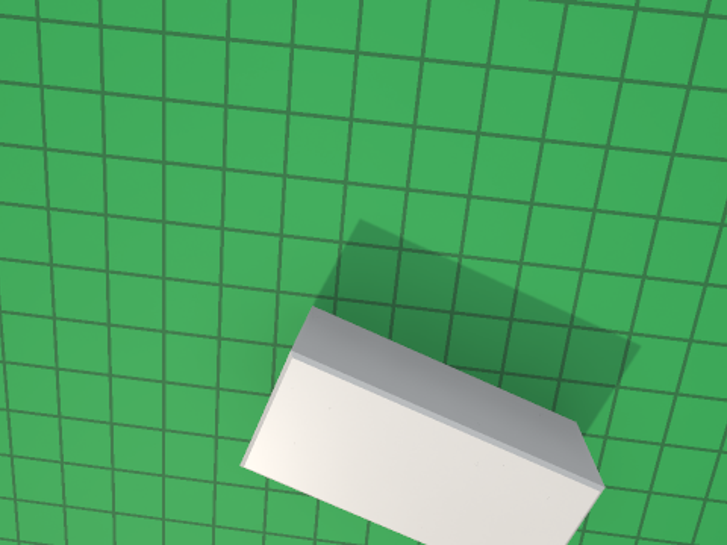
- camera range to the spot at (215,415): 227 mm.
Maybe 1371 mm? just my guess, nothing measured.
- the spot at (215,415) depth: 227 mm.
